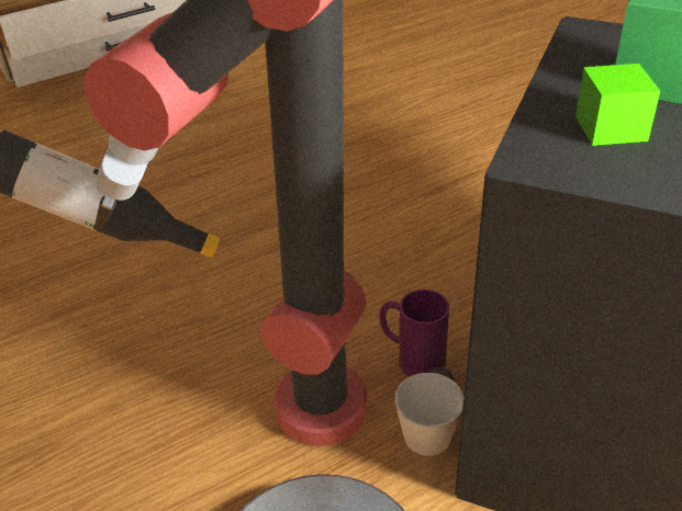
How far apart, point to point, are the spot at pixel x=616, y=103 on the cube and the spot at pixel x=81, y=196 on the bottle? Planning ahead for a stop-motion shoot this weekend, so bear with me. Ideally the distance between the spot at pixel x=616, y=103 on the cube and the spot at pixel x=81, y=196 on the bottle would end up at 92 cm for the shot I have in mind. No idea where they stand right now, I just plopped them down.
approximately 64.7 cm

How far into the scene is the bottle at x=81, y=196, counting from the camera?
approximately 101.9 cm

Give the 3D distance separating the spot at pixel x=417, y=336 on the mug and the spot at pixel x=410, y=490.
approximately 20.5 cm

